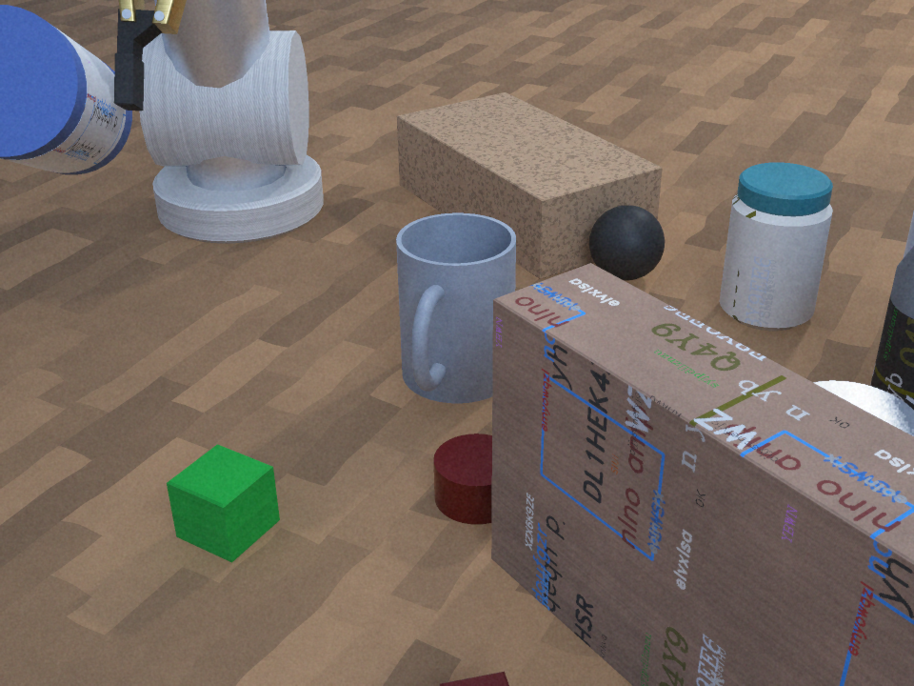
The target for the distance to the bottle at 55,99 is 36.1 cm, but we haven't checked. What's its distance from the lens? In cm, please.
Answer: 45.5
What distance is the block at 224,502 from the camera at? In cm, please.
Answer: 55.6
